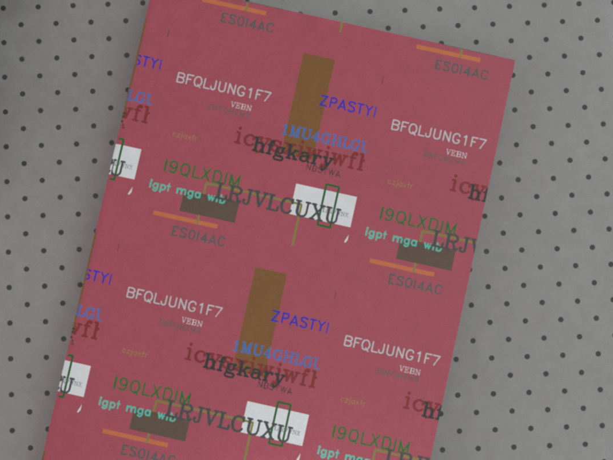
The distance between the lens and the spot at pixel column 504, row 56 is 628 mm.
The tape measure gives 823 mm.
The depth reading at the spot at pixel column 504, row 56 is 823 mm.
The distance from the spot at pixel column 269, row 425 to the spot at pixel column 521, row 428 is 151 mm.
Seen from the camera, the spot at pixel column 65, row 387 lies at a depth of 779 mm.
